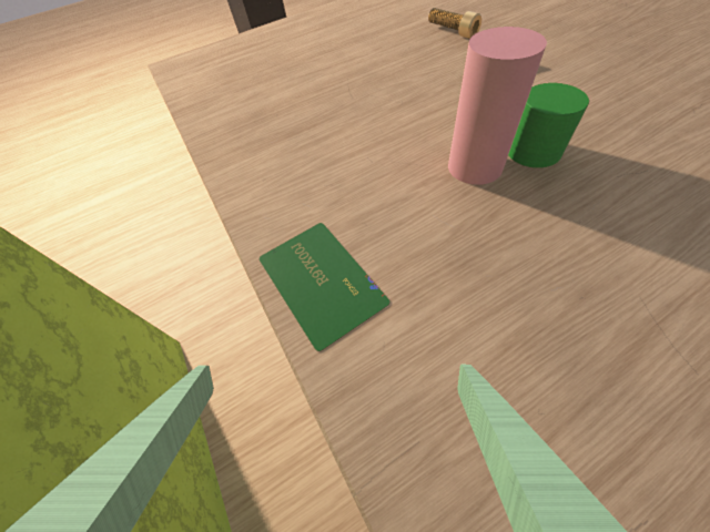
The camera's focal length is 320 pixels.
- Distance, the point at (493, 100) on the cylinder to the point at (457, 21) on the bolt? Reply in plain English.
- Just about 26.9 cm.
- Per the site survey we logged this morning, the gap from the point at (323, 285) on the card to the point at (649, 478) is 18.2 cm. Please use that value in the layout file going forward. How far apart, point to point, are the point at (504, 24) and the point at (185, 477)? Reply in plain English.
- It comes to 88.8 cm.
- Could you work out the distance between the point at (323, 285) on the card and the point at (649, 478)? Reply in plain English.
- It comes to 18.2 cm.
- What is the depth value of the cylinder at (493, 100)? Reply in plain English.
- Depth: 19.2 cm.
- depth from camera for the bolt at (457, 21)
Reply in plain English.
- 37.9 cm from the camera.
